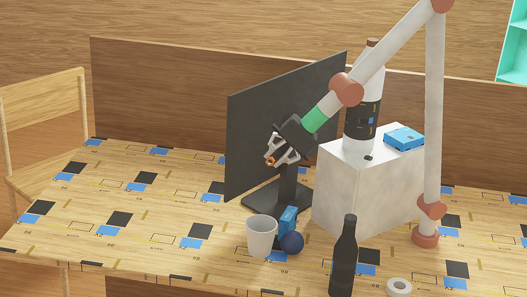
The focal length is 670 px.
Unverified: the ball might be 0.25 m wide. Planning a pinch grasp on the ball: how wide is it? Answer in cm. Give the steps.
Distance from the camera ≈ 180.1 cm
Opposite edges: (279, 242), (303, 242)
Span in pixels = 303 - 279 = 24 px
Physical span = distance from the camera · span in pixels / focal length = 180.1 · 24 / 670 = 6.5 cm
